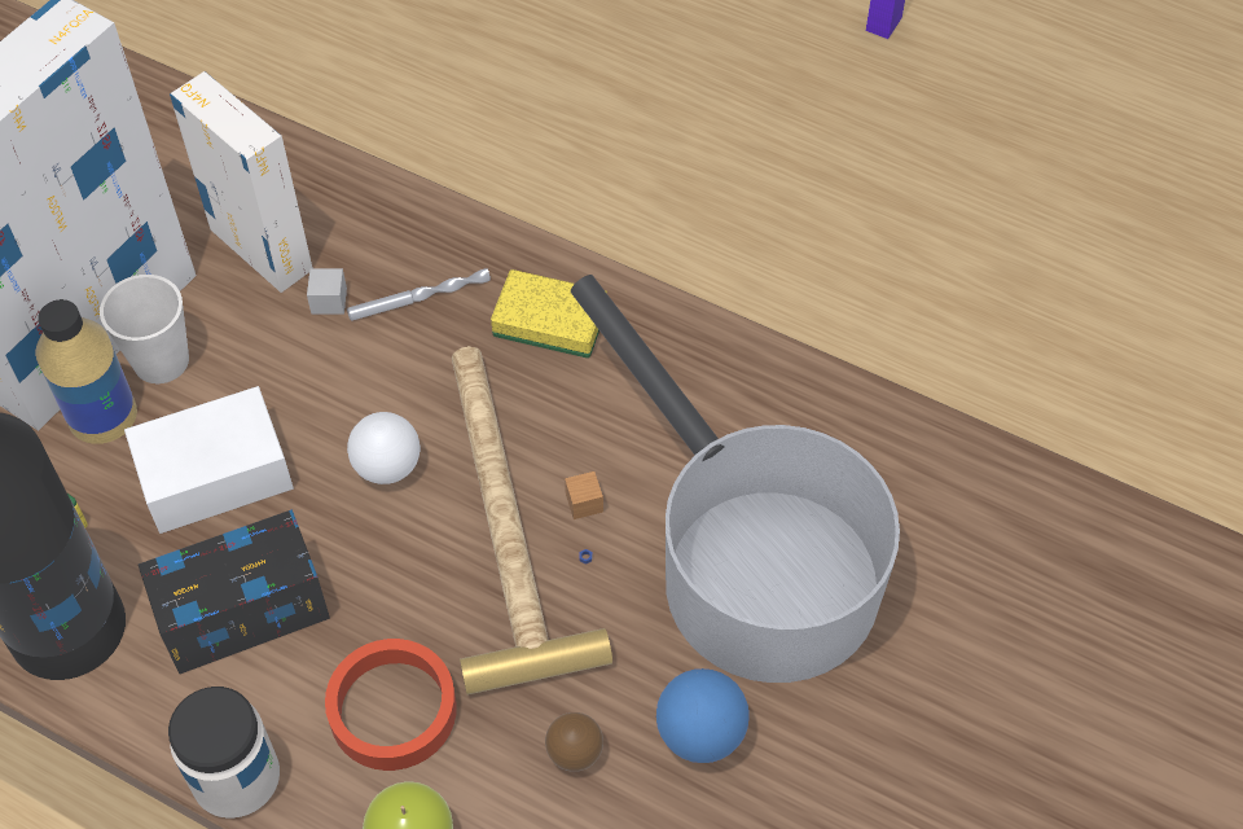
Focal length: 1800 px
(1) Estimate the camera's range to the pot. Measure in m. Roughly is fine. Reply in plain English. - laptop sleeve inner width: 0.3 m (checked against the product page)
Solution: It's about 1.4 m away.
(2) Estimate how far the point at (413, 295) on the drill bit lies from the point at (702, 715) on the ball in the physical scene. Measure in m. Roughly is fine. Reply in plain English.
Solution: Around 0.5 m.
